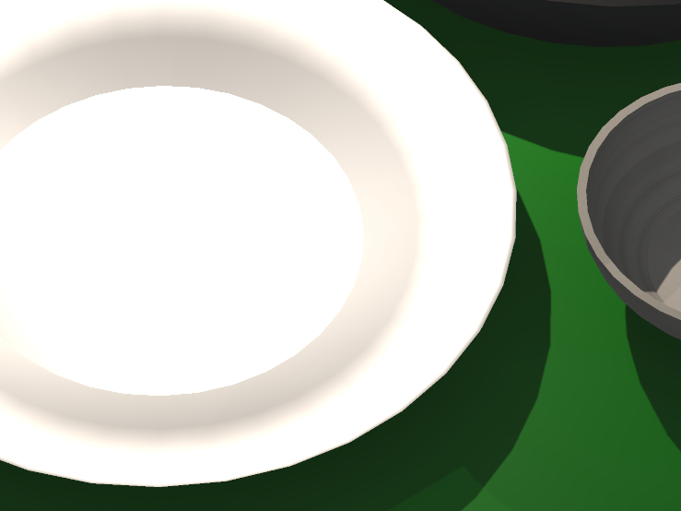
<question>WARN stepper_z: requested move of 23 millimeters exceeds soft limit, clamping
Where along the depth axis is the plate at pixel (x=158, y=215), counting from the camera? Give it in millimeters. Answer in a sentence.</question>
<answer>It's 1046 millimeters away.</answer>
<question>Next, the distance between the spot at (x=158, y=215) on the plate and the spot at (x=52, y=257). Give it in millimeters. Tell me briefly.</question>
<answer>About 39 millimeters apart.</answer>
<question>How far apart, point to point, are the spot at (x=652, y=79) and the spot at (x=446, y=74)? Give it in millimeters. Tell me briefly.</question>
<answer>About 79 millimeters.</answer>
